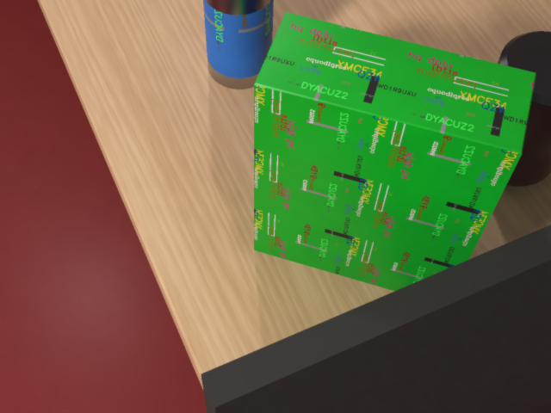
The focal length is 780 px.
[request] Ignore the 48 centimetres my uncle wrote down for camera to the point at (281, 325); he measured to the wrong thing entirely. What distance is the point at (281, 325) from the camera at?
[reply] ~57.2 centimetres
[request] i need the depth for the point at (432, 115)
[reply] ~42.9 centimetres
